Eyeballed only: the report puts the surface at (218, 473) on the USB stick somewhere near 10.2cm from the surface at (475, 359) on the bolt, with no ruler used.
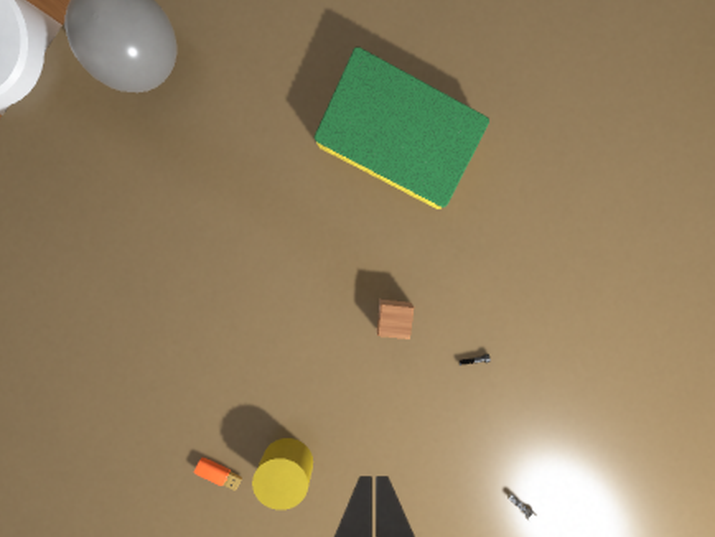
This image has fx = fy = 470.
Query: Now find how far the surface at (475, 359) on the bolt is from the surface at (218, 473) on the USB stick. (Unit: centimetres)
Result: ~23.9 cm
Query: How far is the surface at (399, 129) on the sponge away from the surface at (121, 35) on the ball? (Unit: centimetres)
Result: ~18.6 cm
